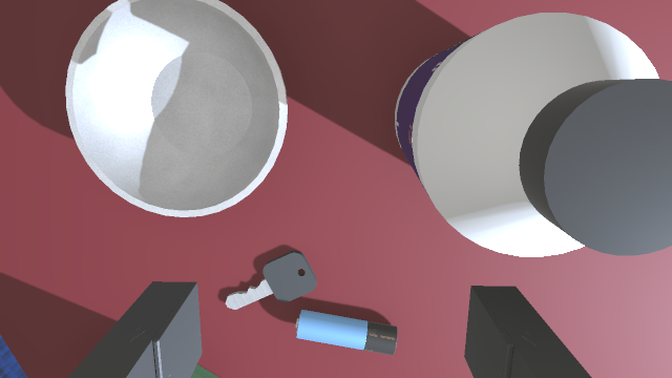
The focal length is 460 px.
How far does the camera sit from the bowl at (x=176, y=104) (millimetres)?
218 millimetres
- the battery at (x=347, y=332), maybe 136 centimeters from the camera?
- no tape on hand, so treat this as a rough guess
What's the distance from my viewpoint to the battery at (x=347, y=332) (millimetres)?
227 millimetres
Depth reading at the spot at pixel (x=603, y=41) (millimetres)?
103 millimetres
